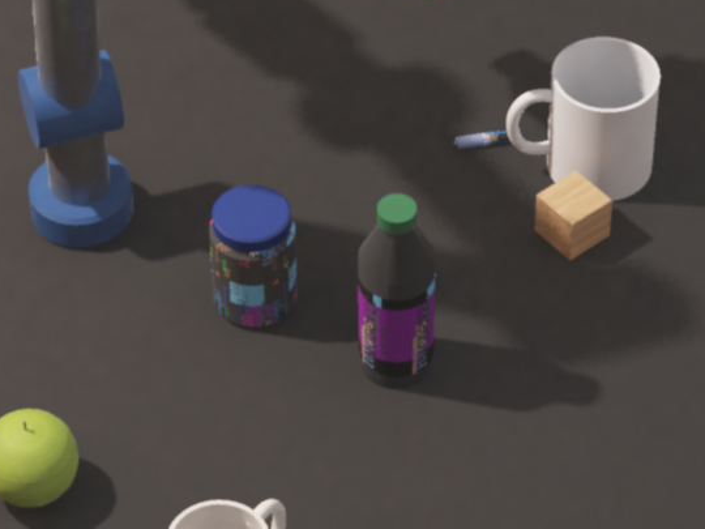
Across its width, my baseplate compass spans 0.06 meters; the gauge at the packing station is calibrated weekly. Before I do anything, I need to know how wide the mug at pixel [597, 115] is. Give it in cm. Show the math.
Depth ≈ 245.0 cm
Opposite edges: (551, 174), (654, 61)
Size in pixels = √((654 − 551)² + (174 − 61)²) = 153 px
Focal length ≈ 2940 px
Real size = depth × size in pixels ÷ focal length = 245.0 × 153 ÷ 2940 = 12.8 cm
